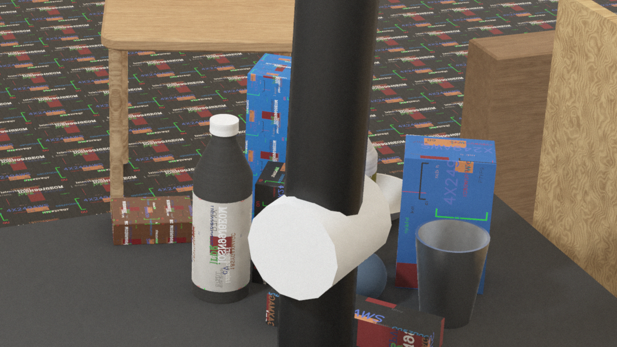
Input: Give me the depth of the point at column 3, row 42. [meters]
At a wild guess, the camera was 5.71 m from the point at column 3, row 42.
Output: about 4.39 m
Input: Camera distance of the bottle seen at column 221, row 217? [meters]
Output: about 1.61 m
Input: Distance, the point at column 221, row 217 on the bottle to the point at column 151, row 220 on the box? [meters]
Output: about 0.18 m
